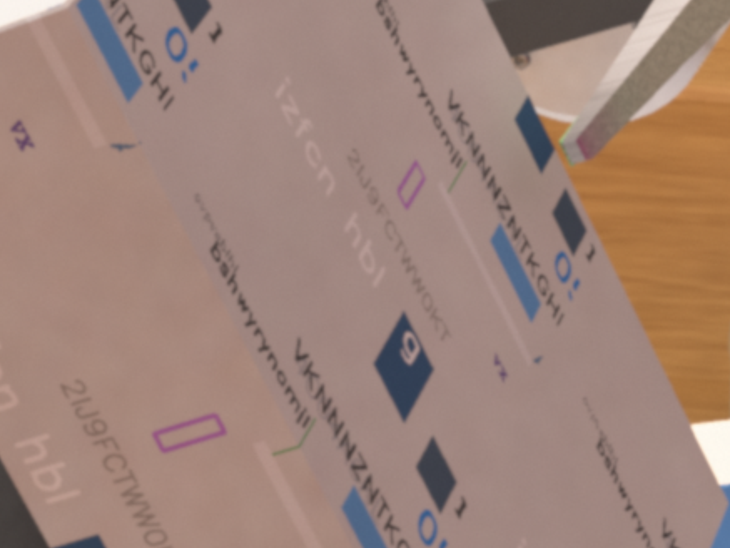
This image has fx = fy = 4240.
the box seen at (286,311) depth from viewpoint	81 centimetres
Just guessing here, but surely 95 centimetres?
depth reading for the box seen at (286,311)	81 centimetres
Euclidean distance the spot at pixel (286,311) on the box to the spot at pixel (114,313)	3 centimetres
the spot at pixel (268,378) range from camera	79 centimetres
